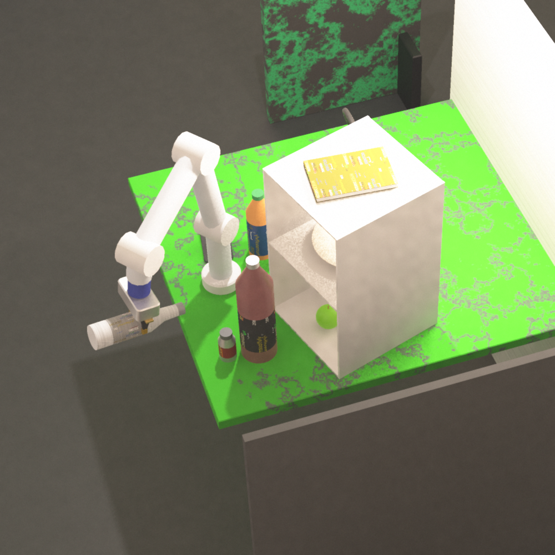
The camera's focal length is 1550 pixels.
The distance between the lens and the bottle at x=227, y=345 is 3.66 metres.
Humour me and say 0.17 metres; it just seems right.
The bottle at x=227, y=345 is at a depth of 3.66 metres.
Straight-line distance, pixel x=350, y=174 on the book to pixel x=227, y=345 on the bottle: 0.53 metres.
